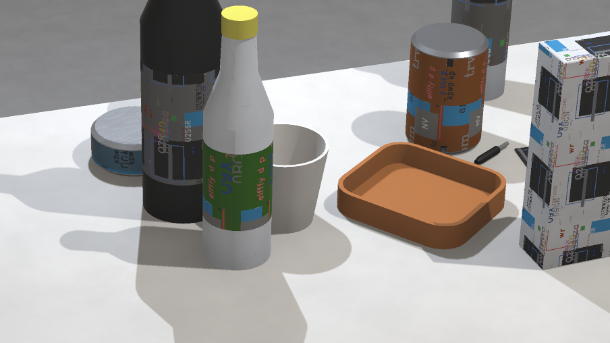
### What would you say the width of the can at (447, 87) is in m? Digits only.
0.07

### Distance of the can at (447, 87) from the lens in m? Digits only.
1.64

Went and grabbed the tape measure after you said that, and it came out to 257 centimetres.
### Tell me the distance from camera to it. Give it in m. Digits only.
2.57

